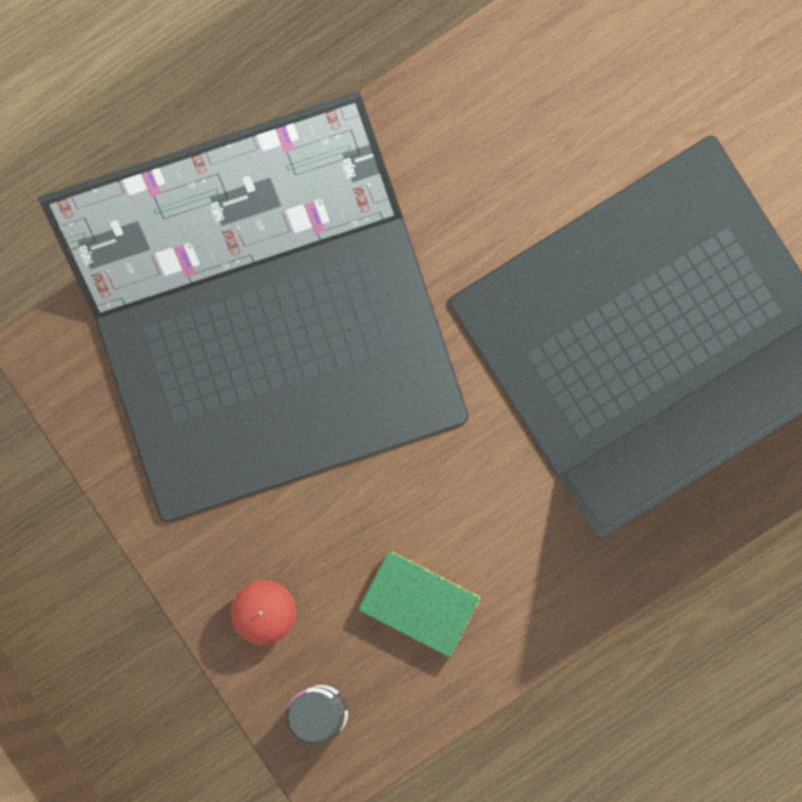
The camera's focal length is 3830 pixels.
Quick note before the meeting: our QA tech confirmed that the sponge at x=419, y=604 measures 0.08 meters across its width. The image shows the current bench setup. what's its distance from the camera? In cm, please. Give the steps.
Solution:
True size = 8.0 cm, as given
Opposite edges: (403, 634), (435, 573)
Apparent size = sqrt((435 - 403)**2 + (634 - 573)**2) = 69 px
Depth = focal length * true size / apparent size = 3830 * 8.0 / 69 = 444.1 cm
